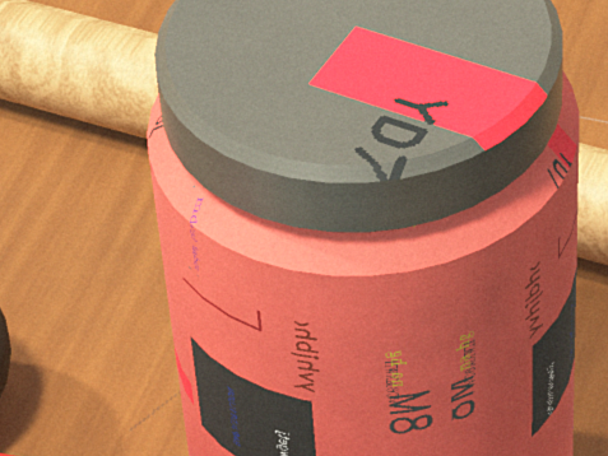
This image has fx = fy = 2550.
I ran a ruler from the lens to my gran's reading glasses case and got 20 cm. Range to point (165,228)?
~44.2 cm

